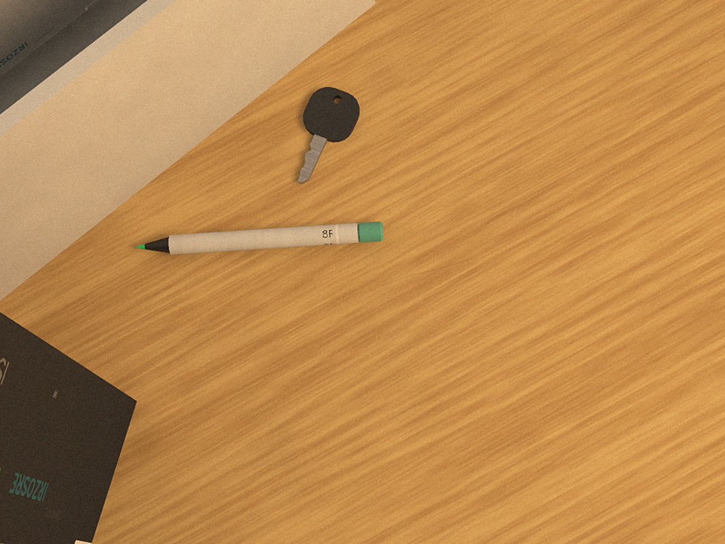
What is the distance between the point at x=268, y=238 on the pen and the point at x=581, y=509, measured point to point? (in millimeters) approx. 176 millimeters
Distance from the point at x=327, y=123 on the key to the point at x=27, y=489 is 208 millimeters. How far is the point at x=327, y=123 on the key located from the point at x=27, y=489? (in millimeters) 208 millimeters
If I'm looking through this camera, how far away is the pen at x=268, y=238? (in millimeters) approx. 554 millimeters
